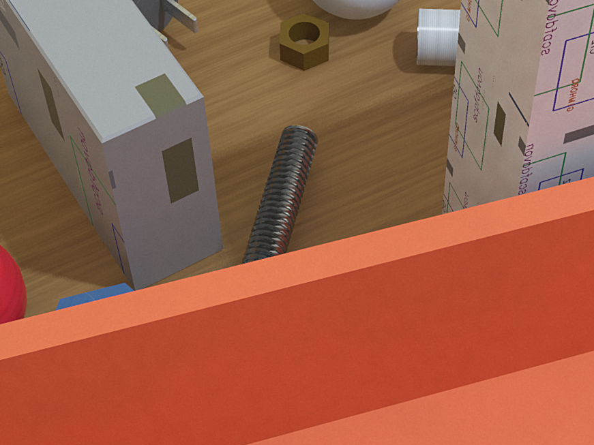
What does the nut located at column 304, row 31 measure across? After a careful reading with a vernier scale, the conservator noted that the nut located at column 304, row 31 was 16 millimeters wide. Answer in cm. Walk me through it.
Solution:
True size ≈ 1.6 cm (as stated)
Answer: 1.6 cm
